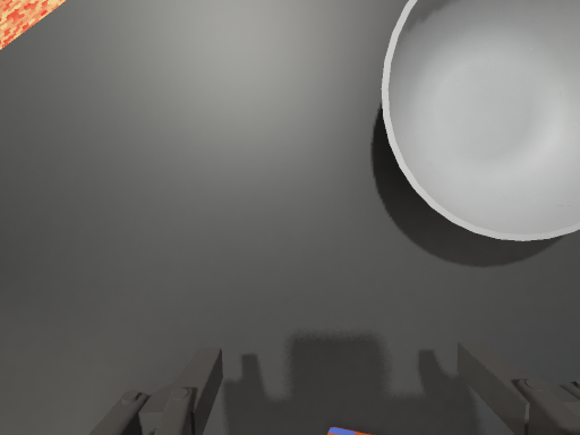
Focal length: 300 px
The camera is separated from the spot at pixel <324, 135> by 17 cm.
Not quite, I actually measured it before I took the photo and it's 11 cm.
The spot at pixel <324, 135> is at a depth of 11 cm.
